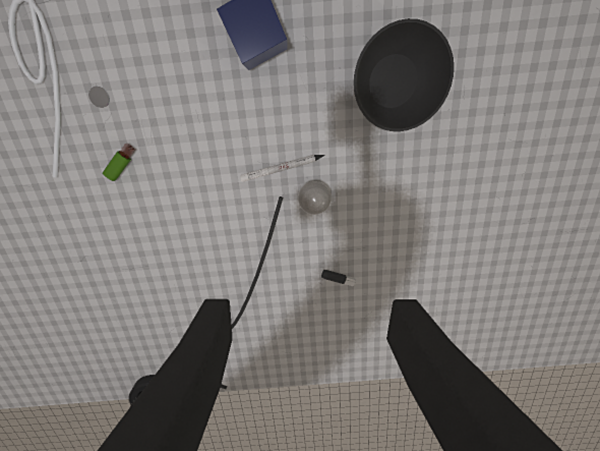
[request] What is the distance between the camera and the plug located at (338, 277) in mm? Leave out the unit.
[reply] 428
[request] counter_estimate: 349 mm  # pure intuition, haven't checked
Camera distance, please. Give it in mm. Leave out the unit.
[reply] 428
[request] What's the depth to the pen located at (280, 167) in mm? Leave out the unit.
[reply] 369
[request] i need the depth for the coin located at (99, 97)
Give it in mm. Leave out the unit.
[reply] 338
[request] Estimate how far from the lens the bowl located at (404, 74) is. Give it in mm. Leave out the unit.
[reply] 341
